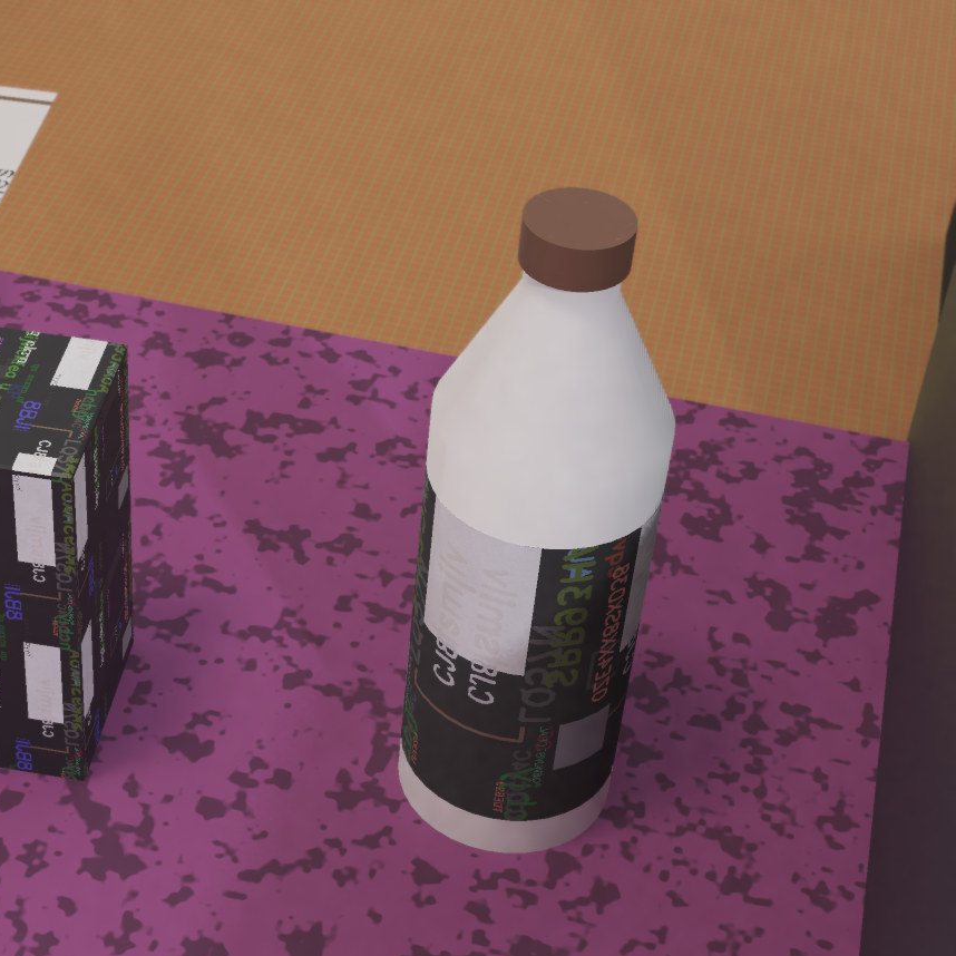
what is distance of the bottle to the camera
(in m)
0.59

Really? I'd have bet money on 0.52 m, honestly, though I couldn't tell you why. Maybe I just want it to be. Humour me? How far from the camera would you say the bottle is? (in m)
0.59

